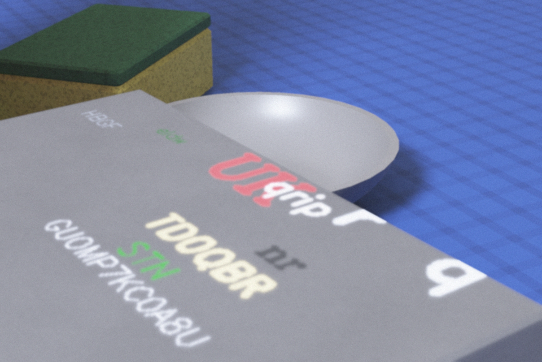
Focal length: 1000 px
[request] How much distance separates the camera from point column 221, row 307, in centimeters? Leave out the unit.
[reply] 15.1
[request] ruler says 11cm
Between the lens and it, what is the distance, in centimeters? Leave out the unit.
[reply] 11
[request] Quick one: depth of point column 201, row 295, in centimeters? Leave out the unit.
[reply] 11.2
